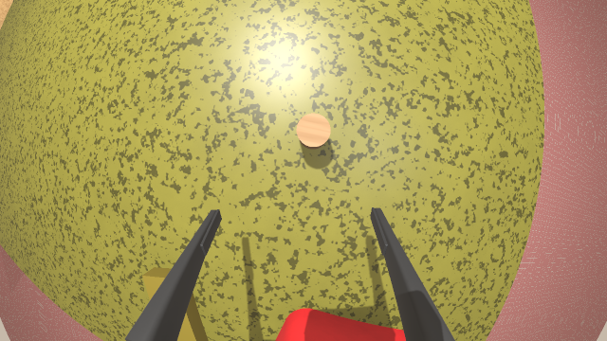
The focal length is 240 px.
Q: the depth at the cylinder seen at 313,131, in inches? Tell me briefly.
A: I'd say 7.4 in.
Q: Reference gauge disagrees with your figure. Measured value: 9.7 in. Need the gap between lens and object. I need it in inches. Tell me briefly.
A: That's given as 9.7 in.
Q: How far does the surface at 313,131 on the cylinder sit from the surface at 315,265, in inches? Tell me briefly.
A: I get 6.6 in.
